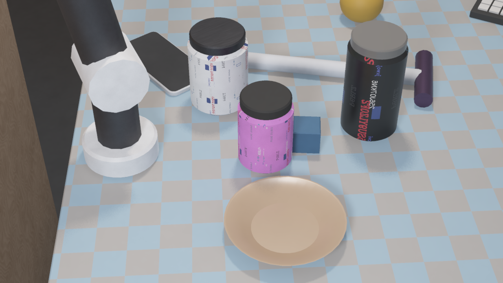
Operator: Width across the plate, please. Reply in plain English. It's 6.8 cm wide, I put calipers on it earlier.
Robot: Measured across, the plate comes to 6.8 cm.
